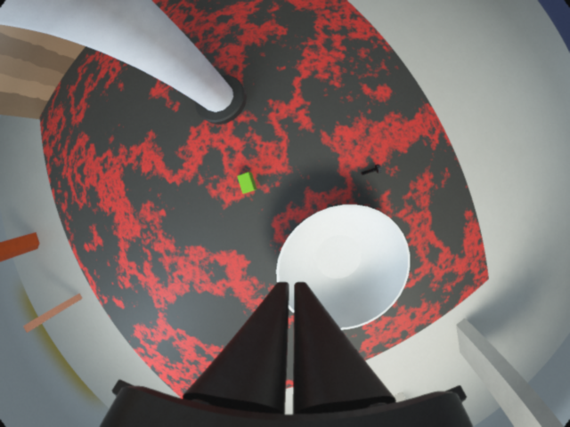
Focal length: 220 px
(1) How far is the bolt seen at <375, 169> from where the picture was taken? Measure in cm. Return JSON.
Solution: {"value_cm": 32.6}
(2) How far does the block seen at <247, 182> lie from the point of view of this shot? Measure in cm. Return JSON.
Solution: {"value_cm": 33.1}
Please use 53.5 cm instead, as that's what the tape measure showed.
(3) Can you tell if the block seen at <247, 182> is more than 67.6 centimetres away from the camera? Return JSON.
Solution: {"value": false}
